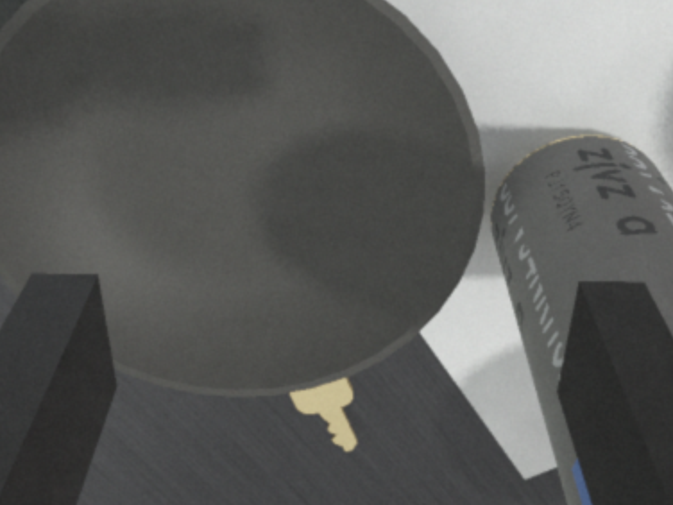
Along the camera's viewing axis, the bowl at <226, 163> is 0.242 m out.
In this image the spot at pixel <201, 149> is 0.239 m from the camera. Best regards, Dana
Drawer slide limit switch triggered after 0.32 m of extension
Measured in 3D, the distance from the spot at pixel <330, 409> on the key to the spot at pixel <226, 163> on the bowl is 0.104 m.
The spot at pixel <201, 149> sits 0.239 m from the camera.
